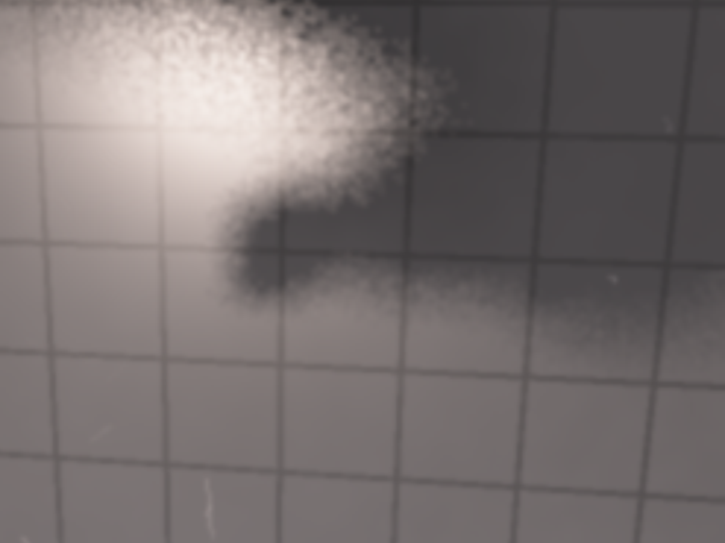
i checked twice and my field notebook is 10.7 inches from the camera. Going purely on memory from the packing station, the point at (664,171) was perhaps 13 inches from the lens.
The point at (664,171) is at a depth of 11 inches.
